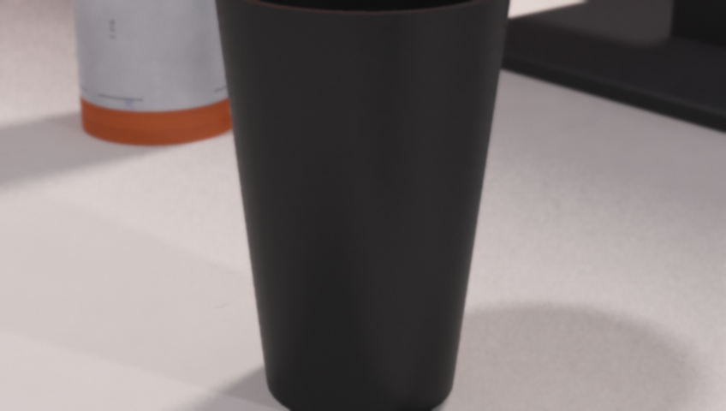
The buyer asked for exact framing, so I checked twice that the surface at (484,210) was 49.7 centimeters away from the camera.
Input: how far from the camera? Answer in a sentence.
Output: Measured from the camera, the surface at (484,210) is 49.7 centimeters away.
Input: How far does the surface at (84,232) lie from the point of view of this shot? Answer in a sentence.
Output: The depth of the surface at (84,232) is 47.4 centimeters.
